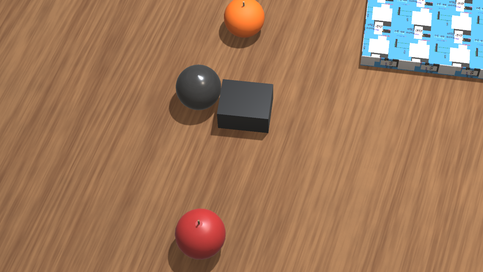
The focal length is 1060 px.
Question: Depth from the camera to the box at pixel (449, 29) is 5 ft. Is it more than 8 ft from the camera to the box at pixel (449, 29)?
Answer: No

